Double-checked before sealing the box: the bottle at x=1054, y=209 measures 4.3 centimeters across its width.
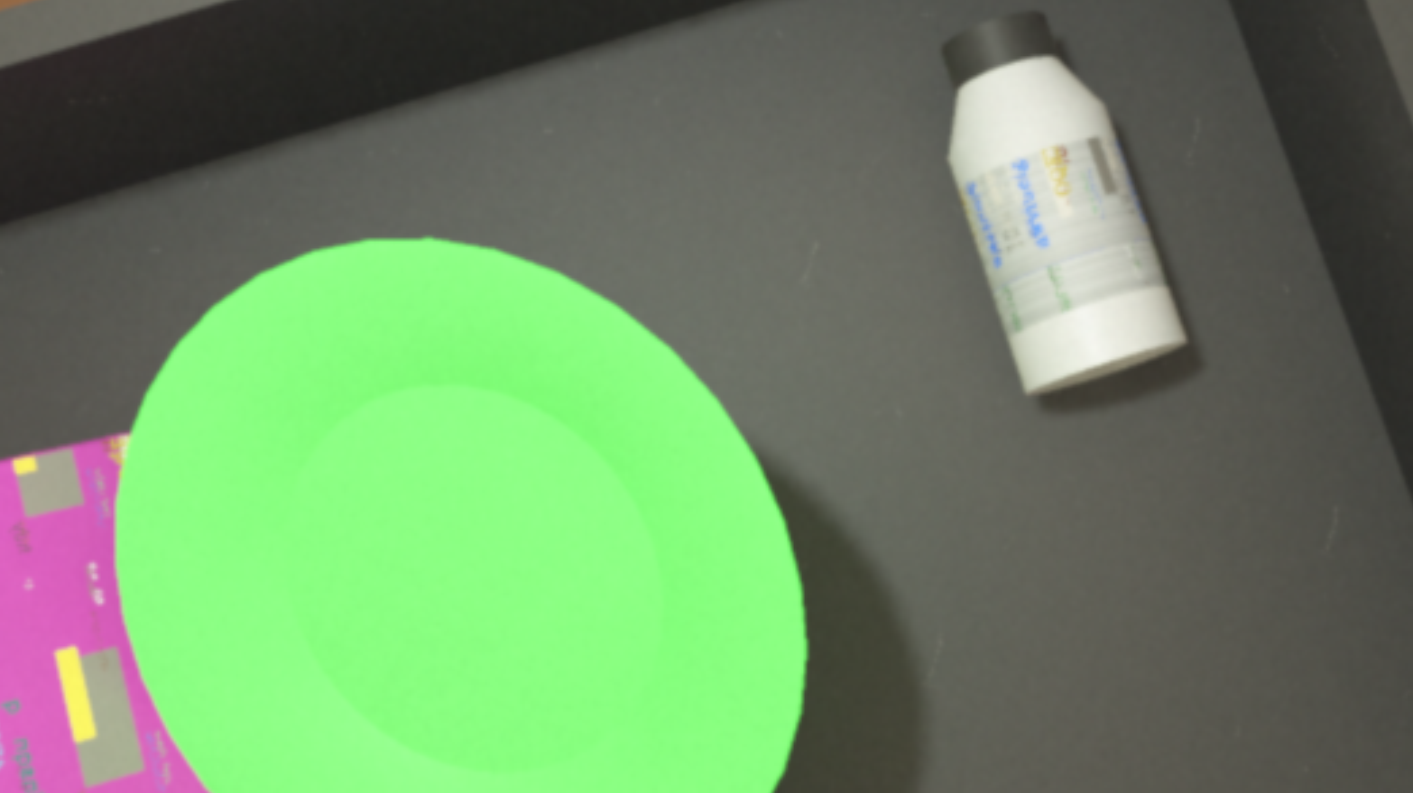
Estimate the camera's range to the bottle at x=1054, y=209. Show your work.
True size ≈ 4.3 cm (your figure)
Edge pixels: (969, 223), (1126, 171)
Apparent size = √((1126 − 969)² + (223 − 171)²) = 165 px
Focal length ≈ 2040 px
Depth = focal length × true size ÷ apparent size = 2040 × 4.3 ÷ 165 = 53.2 cm
